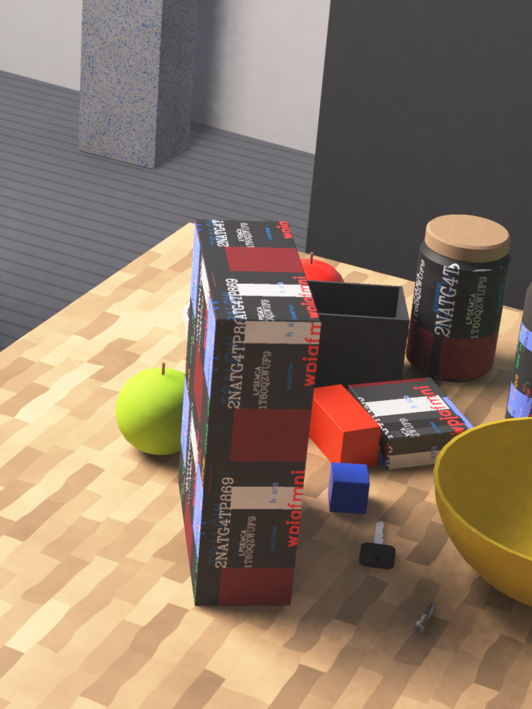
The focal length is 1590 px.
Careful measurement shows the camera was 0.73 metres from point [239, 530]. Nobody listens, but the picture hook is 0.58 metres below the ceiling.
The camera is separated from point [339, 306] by 0.97 metres.
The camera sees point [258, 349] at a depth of 0.69 metres.
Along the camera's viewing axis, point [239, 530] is 0.73 metres out.
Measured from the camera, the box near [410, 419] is 0.88 metres away.
